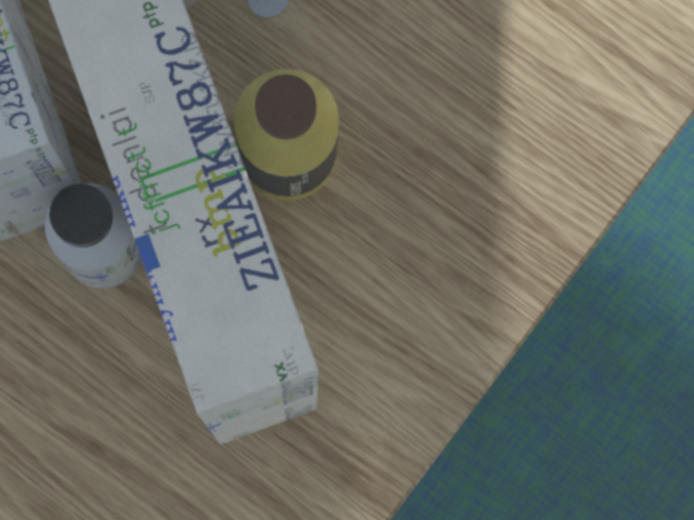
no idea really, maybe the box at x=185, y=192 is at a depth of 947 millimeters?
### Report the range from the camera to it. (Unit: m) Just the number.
1.035

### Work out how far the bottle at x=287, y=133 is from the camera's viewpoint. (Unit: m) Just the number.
1.175

